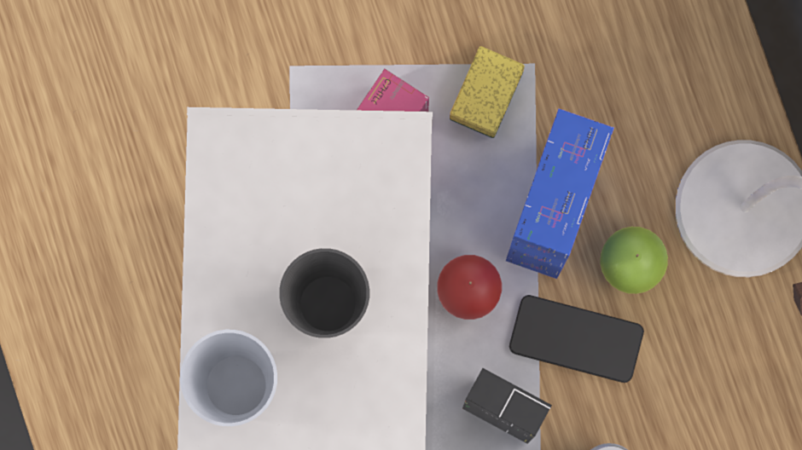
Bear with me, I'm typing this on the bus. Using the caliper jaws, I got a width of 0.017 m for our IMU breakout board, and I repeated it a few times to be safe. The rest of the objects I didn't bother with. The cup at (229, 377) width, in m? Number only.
0.09

